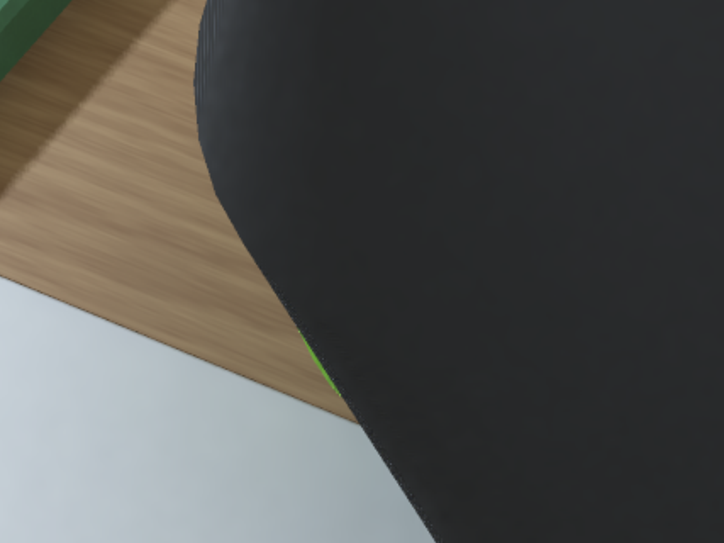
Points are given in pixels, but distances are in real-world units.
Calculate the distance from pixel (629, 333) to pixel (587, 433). 1.9 cm.
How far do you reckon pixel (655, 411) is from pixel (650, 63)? 4.4 cm.
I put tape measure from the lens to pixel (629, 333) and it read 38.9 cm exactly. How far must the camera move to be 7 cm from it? 31.9 cm.
